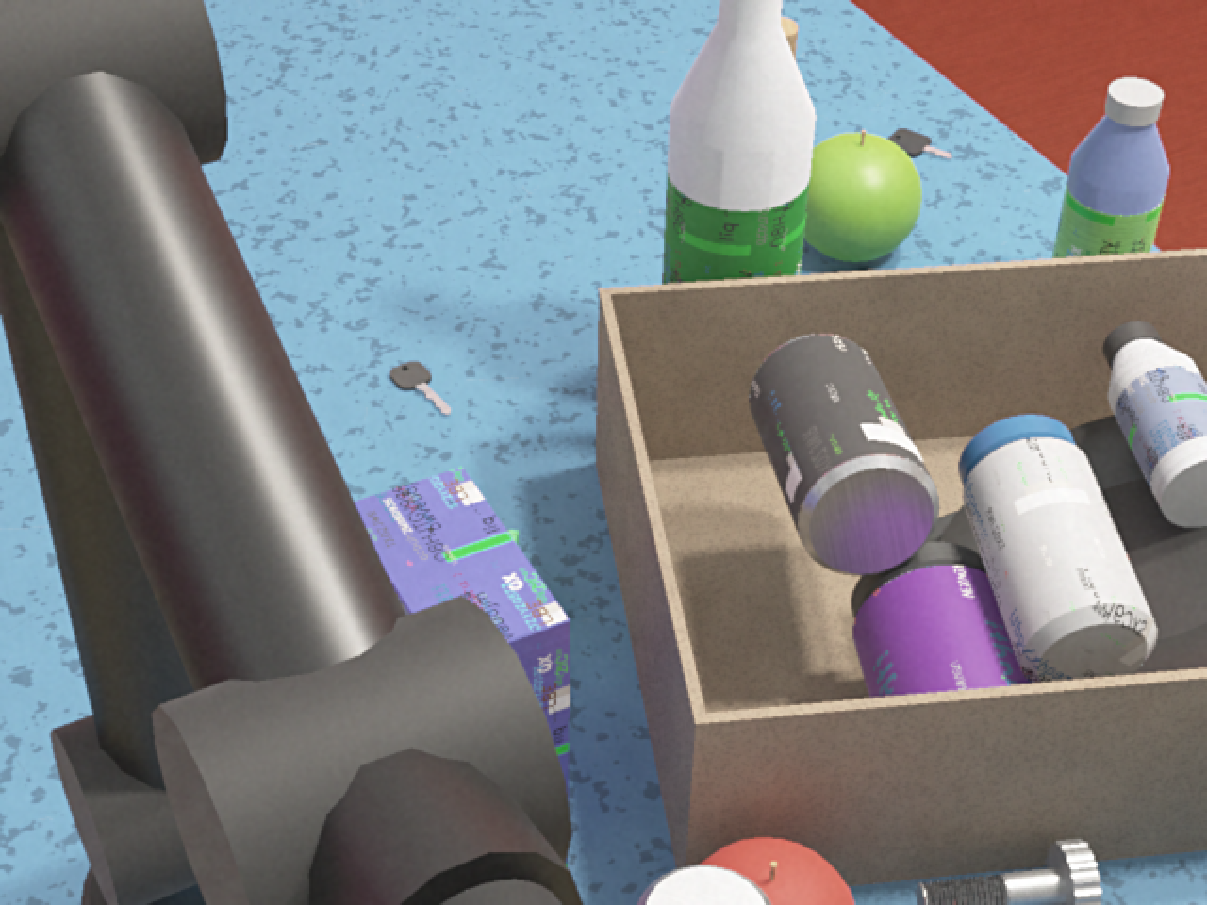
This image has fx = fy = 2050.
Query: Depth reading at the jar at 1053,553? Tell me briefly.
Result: Looks like 35.3 inches.
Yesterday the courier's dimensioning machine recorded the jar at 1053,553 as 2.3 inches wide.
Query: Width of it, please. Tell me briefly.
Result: 2.3 inches
